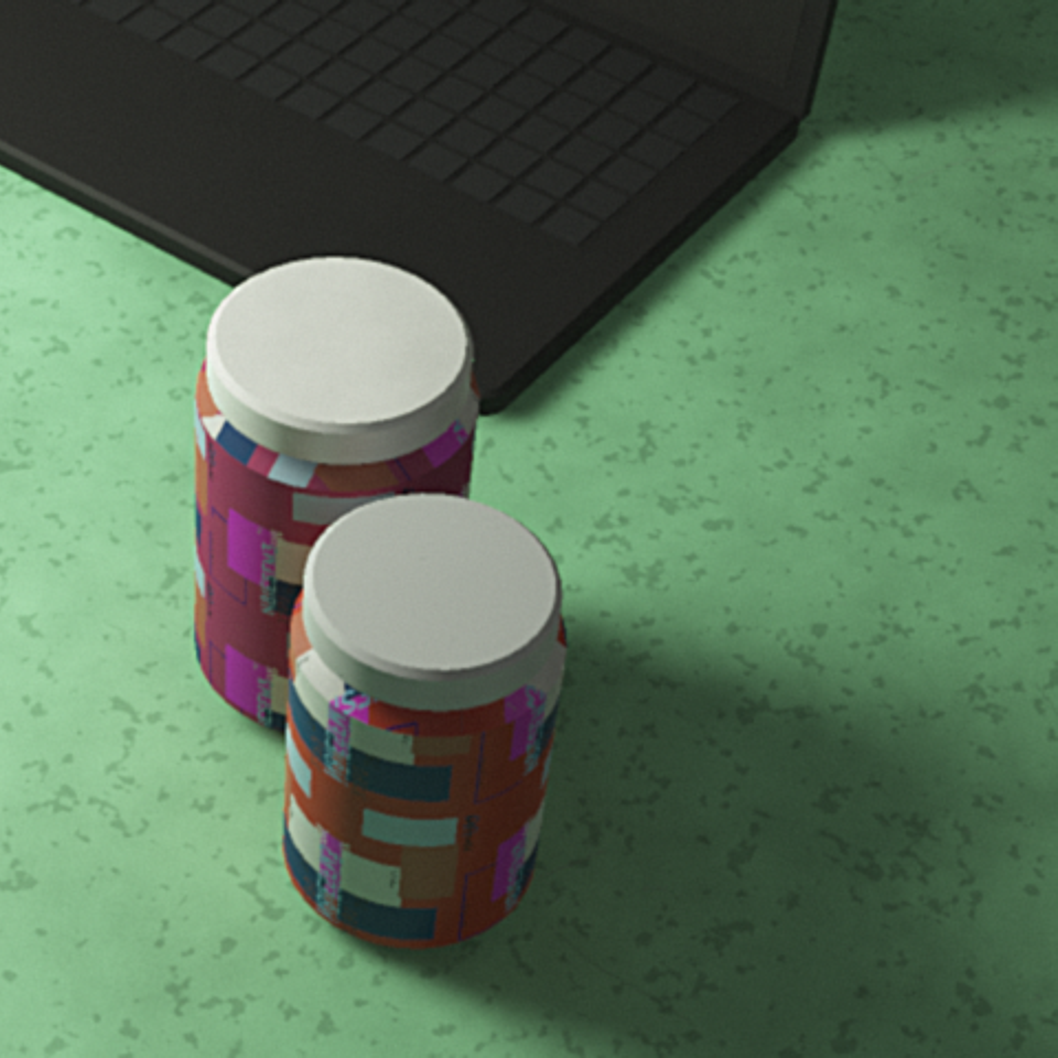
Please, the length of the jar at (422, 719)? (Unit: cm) approx. 13 cm
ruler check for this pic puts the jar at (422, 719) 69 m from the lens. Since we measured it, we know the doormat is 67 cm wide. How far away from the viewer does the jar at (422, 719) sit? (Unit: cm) About 69 cm, going by the photo. Is 69 m a typo?
